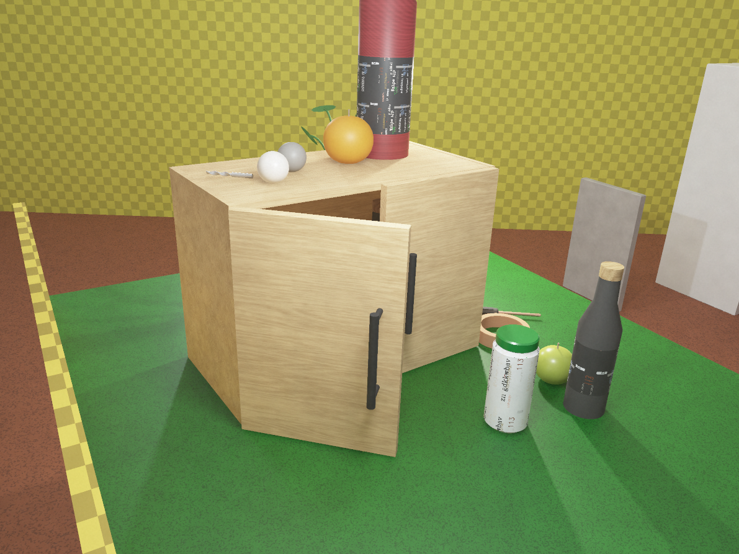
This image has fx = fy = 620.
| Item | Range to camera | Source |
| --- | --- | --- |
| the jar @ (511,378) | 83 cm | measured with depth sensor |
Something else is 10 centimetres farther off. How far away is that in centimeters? That comes to 93 centimetres.
